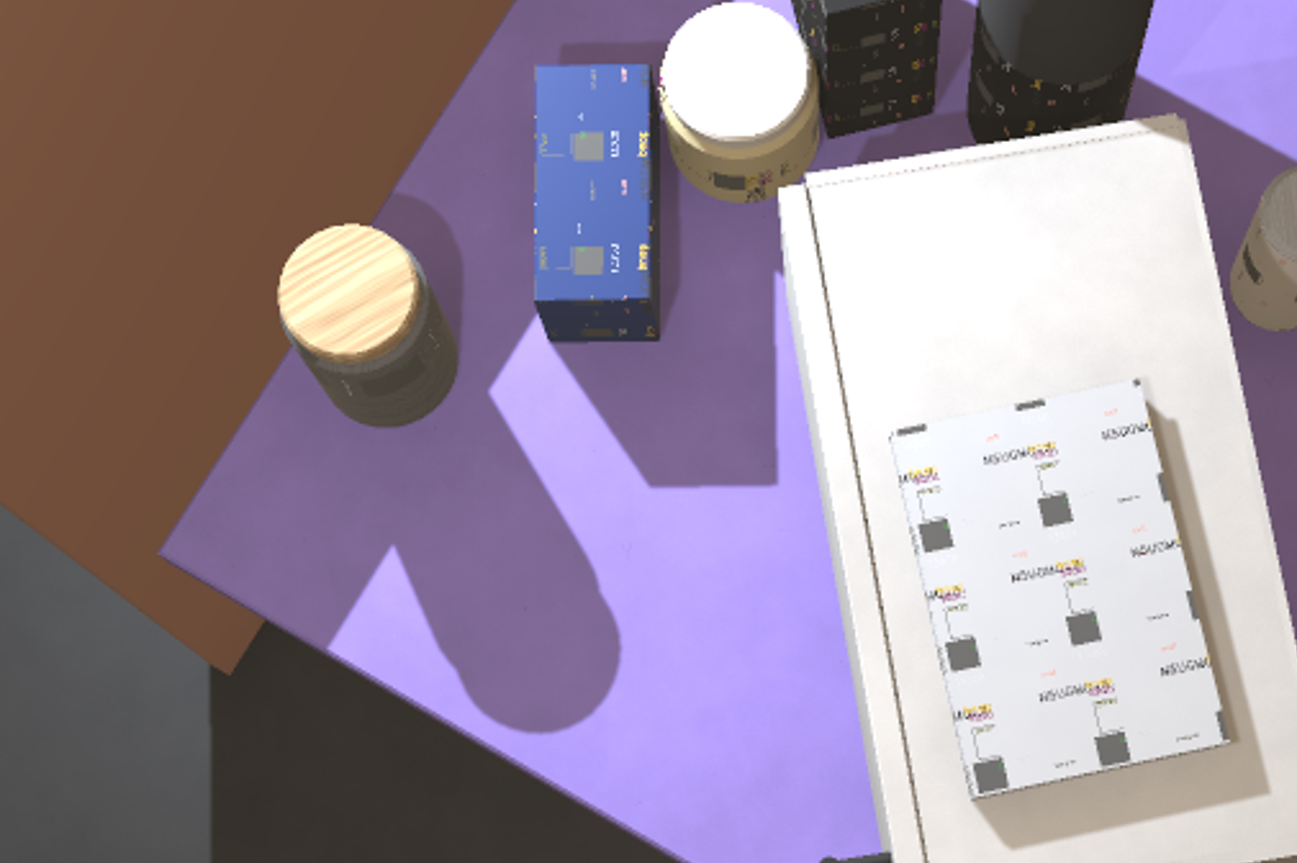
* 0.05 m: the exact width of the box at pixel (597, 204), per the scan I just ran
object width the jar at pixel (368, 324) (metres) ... 0.06
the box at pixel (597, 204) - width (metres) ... 0.05
